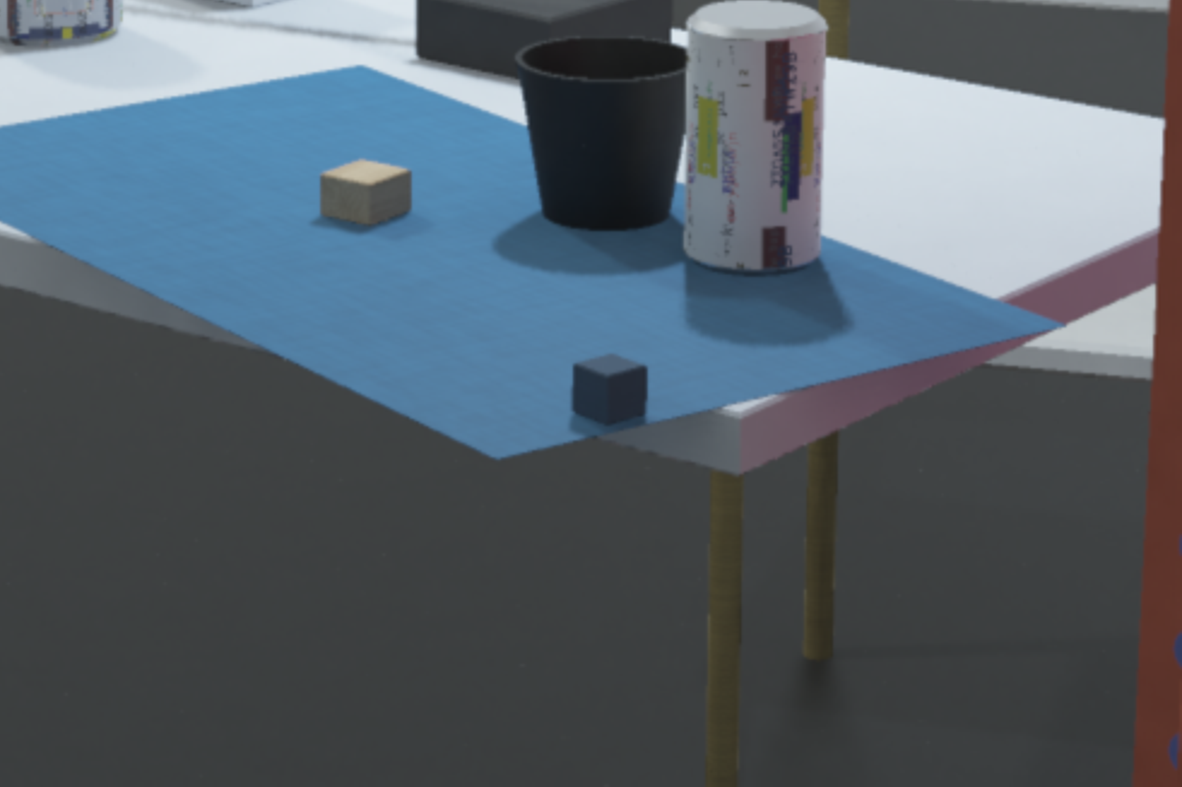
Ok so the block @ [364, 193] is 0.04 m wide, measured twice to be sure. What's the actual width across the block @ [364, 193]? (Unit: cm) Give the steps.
Real size ≈ 4.0 cm (from the question)
Answer: 4.0 cm
